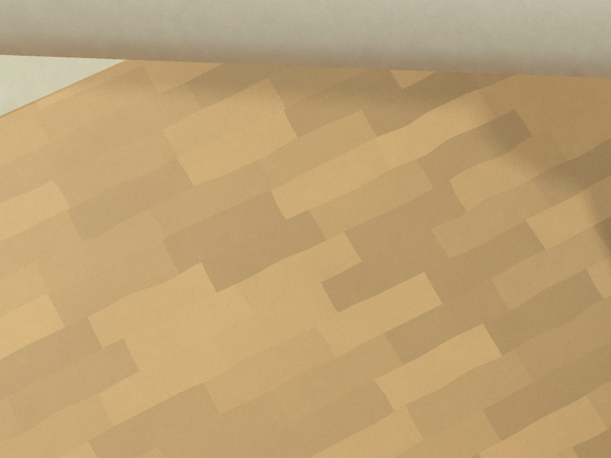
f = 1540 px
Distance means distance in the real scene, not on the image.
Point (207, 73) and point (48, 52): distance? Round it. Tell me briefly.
About 39 cm, straight-line.
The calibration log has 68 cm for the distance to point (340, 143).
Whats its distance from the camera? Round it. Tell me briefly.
From what you told me, 68 cm.
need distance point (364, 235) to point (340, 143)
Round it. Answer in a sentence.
It comes to 4 cm.
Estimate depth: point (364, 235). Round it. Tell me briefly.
66 cm.
